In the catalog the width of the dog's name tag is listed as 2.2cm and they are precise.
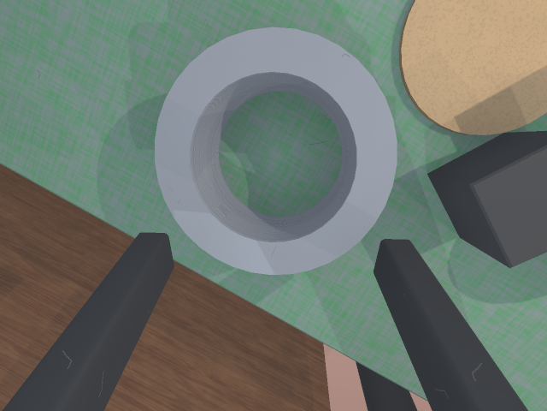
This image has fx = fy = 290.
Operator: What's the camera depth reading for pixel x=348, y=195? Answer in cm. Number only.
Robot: 12.9
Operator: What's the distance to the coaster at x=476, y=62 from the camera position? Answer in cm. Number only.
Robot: 15.1
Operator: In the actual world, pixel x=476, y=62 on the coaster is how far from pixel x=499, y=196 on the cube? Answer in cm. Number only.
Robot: 7.6
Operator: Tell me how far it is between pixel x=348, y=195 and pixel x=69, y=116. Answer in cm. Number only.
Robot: 18.1
